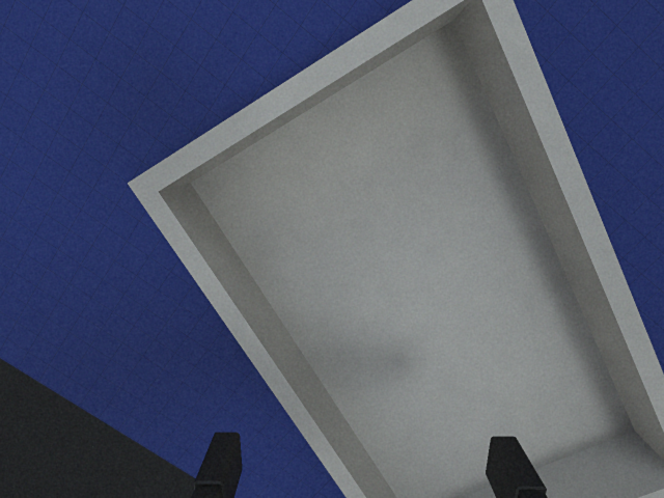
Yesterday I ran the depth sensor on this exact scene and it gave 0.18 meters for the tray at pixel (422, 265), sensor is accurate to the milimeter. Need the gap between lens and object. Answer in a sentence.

Along the camera's viewing axis, the tray at pixel (422, 265) is 0.18 meters out.

